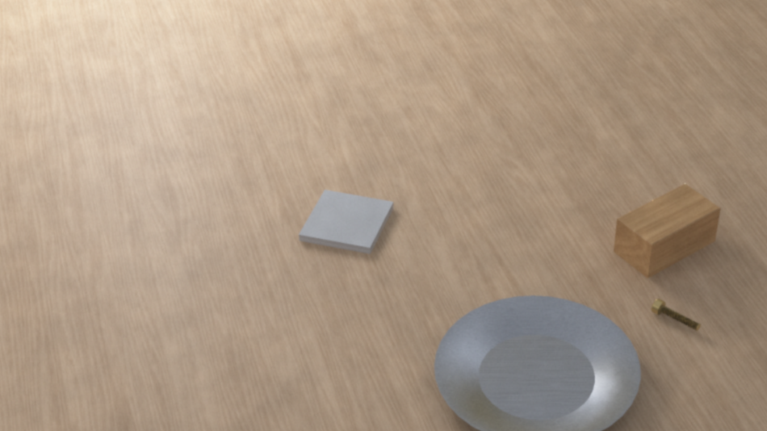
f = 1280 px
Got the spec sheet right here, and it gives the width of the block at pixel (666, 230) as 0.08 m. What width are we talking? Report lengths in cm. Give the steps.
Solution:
Actual span ≈ 8.0 cm (your figure)
There's nothing to calculate: the width is 8.0 cm.
